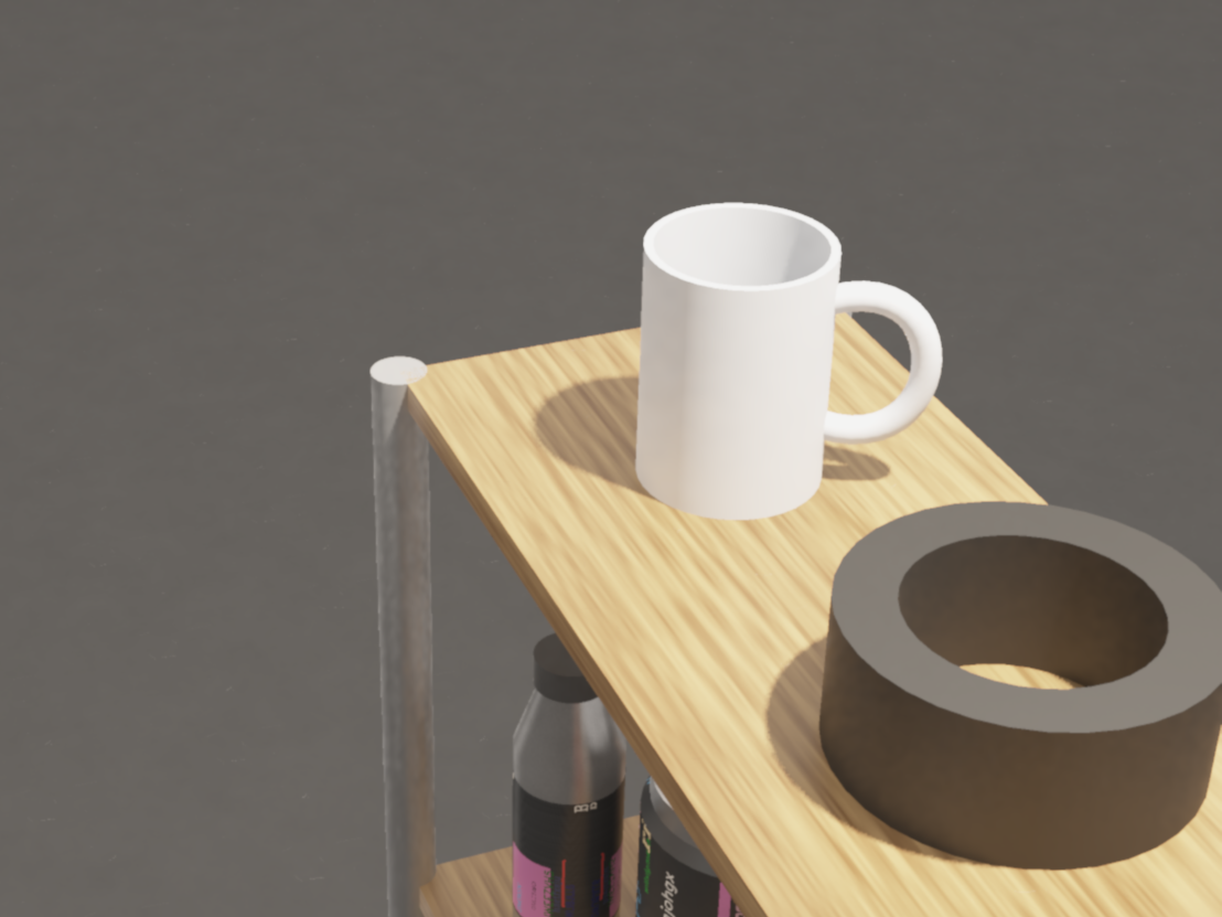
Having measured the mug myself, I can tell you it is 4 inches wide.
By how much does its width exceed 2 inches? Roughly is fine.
2 inches

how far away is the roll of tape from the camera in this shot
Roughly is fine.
approximately 24 inches

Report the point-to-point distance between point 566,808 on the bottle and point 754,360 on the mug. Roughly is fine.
approximately 10 inches

